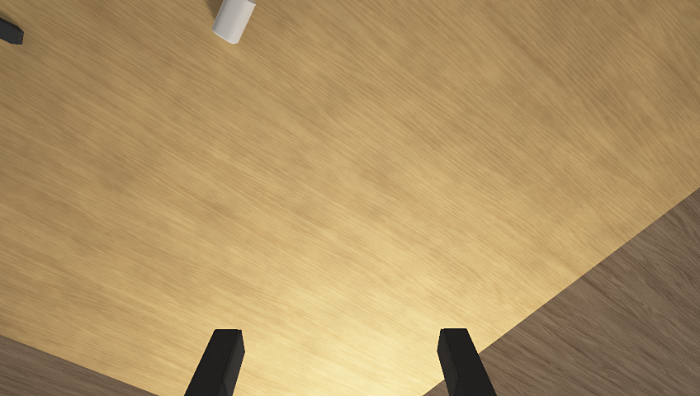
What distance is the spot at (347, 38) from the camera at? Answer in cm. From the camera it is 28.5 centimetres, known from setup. 28.5 centimetres
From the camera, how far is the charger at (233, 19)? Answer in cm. about 26.2 centimetres
